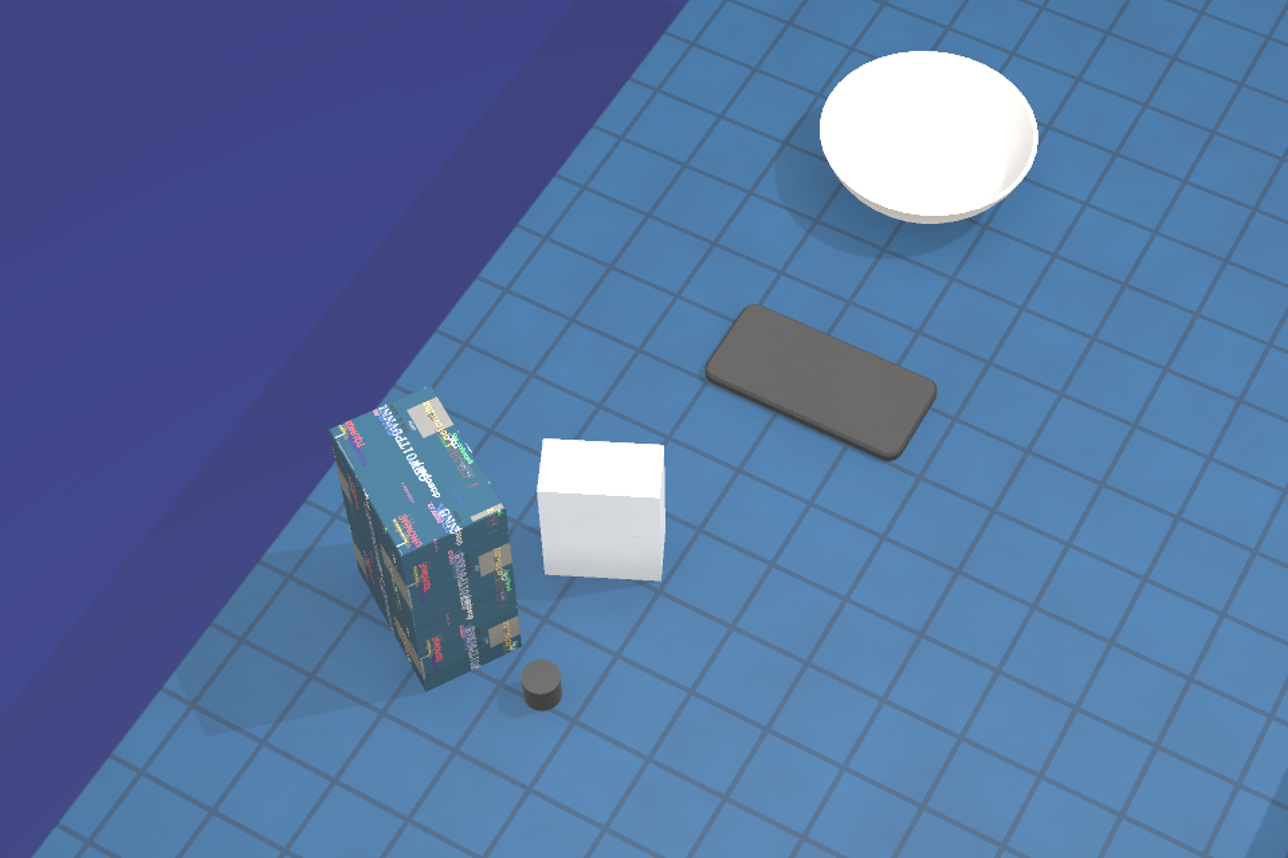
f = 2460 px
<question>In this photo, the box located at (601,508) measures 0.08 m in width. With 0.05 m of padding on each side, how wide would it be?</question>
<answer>That comes to 0.18 m.</answer>
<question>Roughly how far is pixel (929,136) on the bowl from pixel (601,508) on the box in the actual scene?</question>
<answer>Straight line: 0.46 m.</answer>
